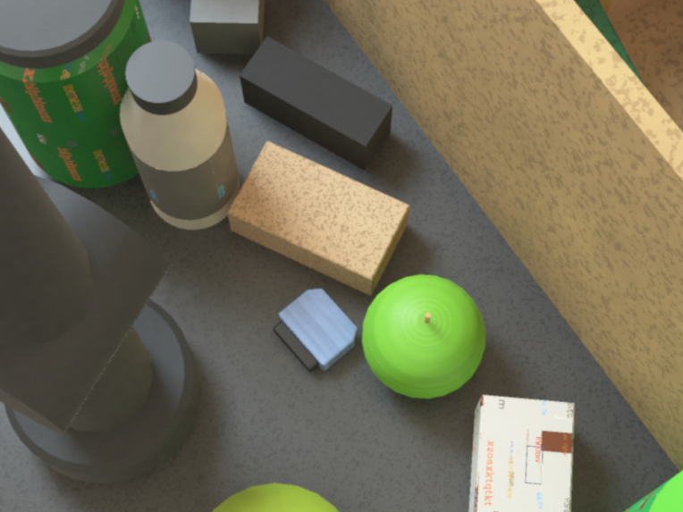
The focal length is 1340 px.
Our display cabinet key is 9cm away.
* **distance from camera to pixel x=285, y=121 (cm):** 72
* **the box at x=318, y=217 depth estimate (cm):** 68
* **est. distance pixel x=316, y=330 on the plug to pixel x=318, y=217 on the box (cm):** 6
